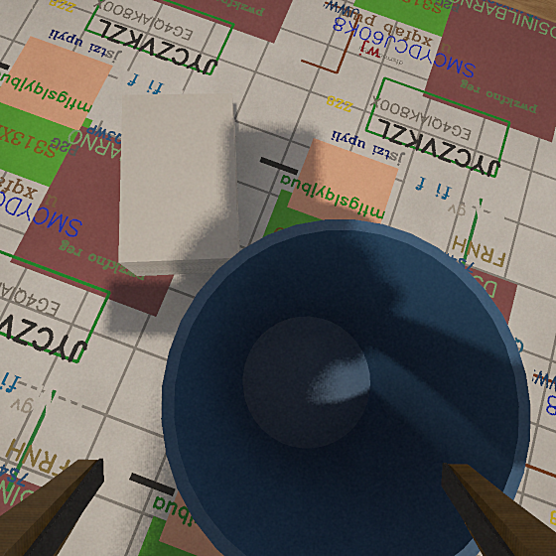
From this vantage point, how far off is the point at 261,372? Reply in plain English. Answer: 182 millimeters from the camera.
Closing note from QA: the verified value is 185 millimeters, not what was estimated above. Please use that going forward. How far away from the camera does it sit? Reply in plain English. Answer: No need to estimate: it's 185 millimeters.
